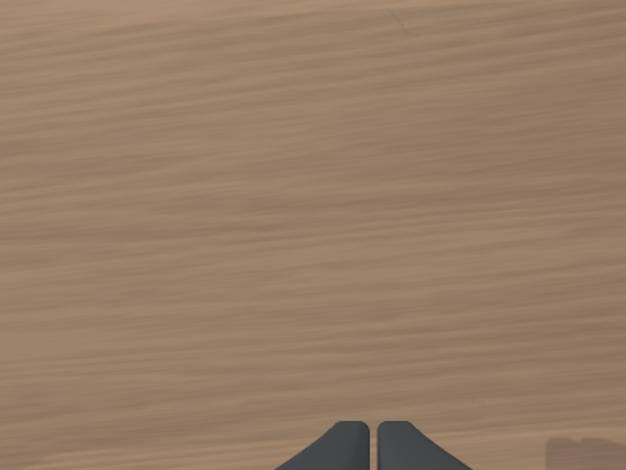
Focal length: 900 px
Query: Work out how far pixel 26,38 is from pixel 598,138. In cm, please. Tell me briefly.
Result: approx 13.6 cm
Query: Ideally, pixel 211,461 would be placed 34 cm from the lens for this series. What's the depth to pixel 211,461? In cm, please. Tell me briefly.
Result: Its depth is about 22.7 cm.
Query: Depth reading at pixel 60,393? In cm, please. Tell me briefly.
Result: Its depth is about 22.9 cm.
